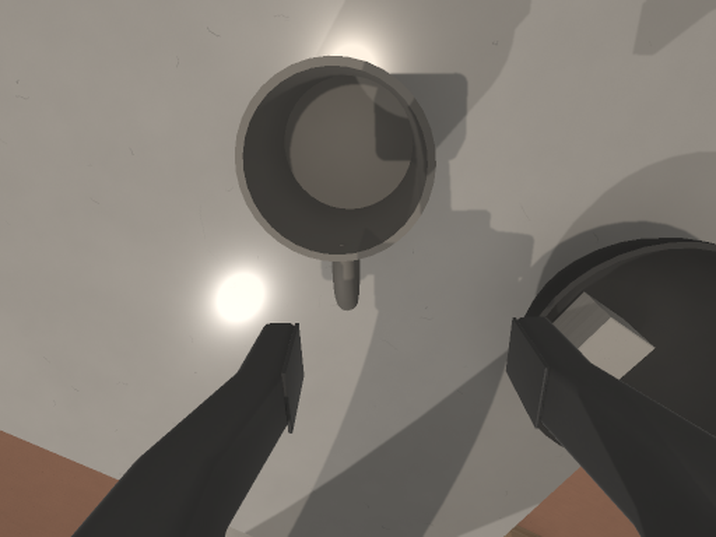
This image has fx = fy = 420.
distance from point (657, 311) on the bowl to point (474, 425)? About 13.6 cm.
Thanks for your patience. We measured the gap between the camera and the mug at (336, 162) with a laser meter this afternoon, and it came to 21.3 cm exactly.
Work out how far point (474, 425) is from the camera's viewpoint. About 27.8 cm.
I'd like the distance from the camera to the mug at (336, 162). 21.3 cm.
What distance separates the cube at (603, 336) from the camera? About 20.7 cm.
